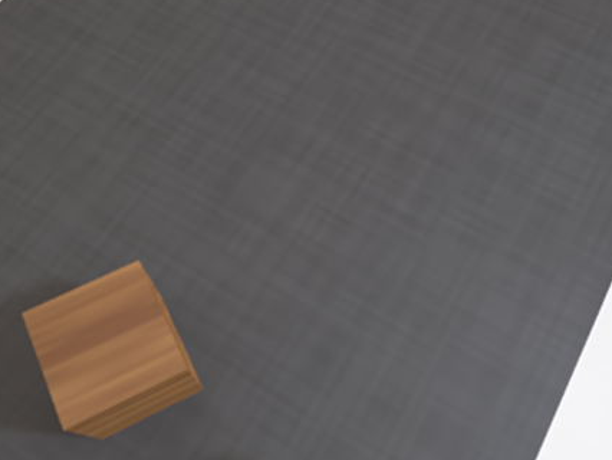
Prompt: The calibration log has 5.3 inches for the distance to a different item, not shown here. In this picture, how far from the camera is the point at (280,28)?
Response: Around 11.3 inches.

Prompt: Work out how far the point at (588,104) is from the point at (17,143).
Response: It comes to 10.5 inches.

